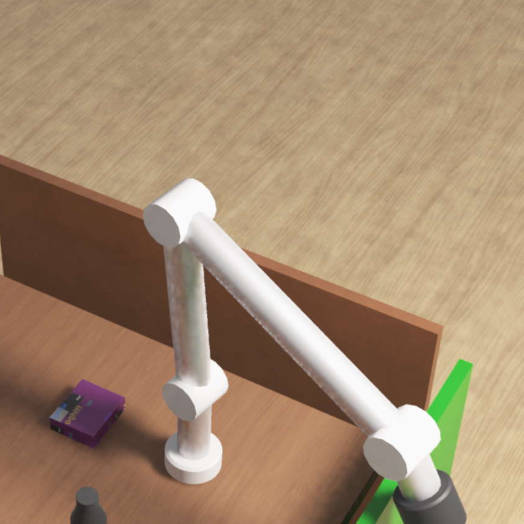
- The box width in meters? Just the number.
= 0.08
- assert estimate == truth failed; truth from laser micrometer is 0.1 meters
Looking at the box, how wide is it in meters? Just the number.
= 0.1
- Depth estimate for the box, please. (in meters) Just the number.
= 2.64
